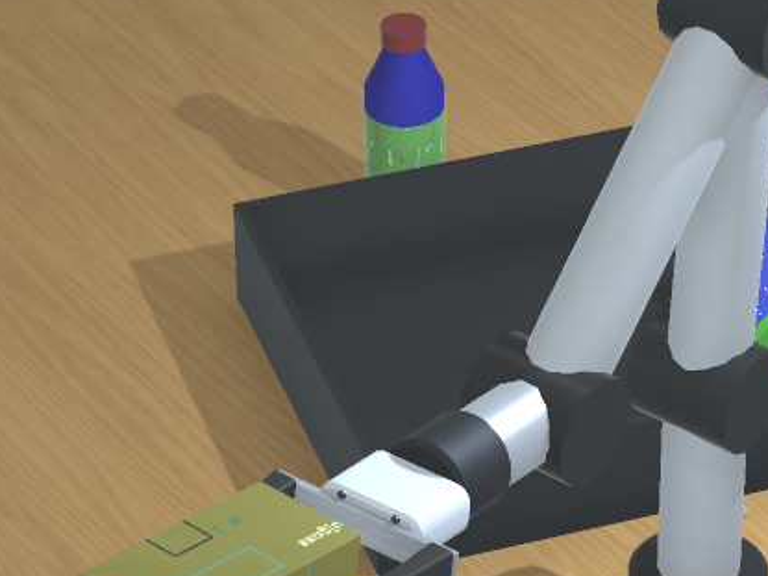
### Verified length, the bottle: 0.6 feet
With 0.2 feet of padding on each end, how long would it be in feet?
1

